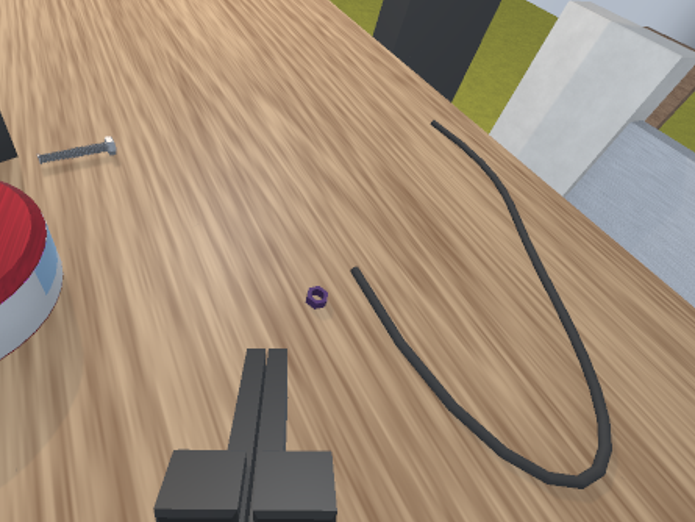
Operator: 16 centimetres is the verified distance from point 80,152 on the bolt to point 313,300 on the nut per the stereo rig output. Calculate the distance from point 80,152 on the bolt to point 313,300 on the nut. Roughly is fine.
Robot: 16 centimetres
